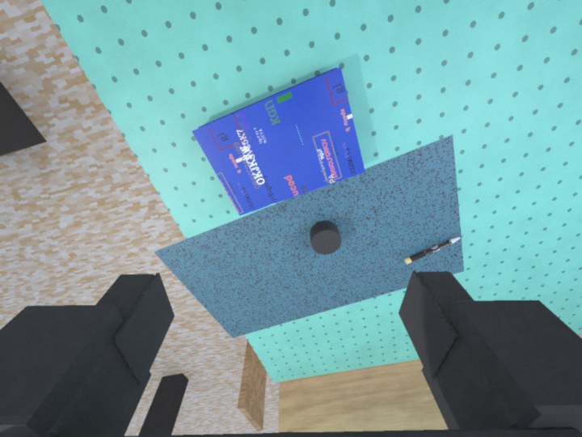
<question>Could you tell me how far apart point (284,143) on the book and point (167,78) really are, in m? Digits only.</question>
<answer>0.153</answer>
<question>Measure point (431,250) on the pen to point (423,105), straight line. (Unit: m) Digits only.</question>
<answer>0.23</answer>
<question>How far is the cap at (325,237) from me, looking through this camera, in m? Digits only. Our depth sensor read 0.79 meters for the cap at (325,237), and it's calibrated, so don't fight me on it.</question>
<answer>0.79</answer>
